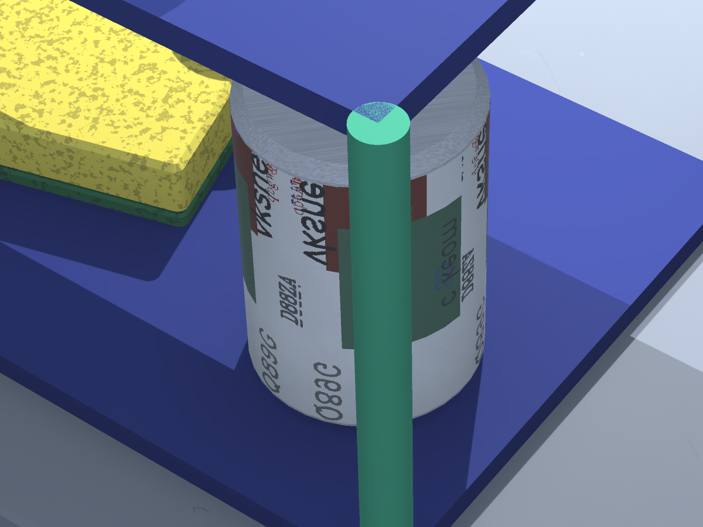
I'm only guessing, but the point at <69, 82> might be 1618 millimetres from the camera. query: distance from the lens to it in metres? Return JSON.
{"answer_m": 0.836}

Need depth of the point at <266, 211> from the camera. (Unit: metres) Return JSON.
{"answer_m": 0.71}

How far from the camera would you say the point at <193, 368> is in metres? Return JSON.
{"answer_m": 0.783}

